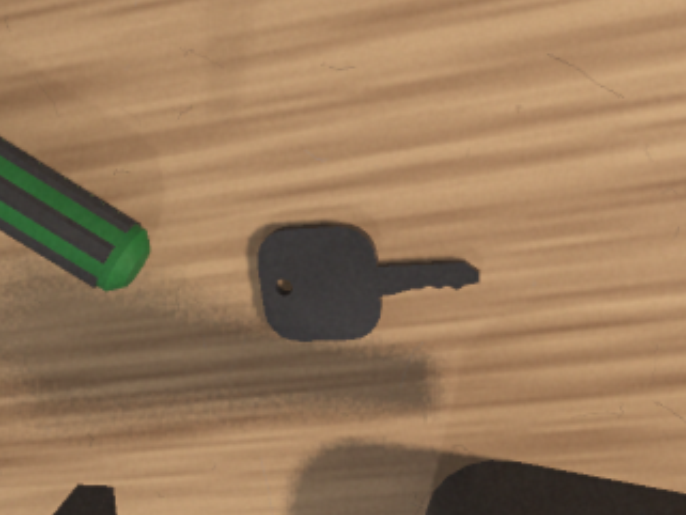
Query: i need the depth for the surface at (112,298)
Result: approx. 19.7 centimeters
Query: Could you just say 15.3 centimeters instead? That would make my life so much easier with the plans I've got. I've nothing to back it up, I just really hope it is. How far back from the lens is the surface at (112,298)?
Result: approx. 19.7 centimeters
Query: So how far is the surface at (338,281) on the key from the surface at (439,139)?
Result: approx. 3.8 centimeters
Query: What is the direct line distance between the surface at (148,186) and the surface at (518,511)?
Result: approx. 10.8 centimeters
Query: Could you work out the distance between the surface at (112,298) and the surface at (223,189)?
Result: approx. 4 centimeters
